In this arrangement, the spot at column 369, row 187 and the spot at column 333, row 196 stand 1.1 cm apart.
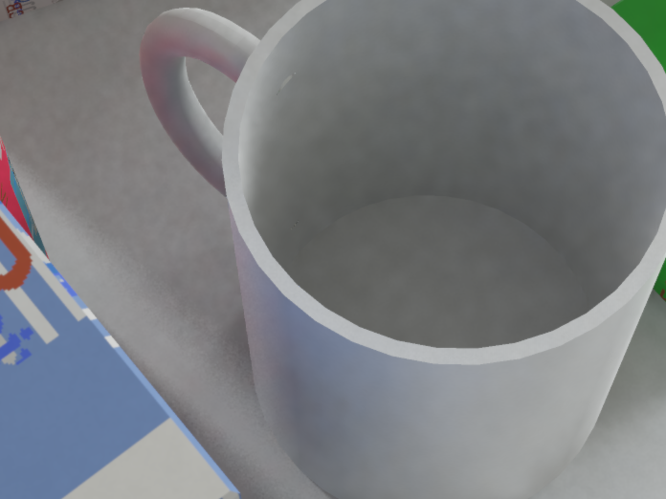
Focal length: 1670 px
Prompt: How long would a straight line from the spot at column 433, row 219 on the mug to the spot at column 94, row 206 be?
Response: ~8.5 cm

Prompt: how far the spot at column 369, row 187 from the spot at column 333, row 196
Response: 1.1 cm

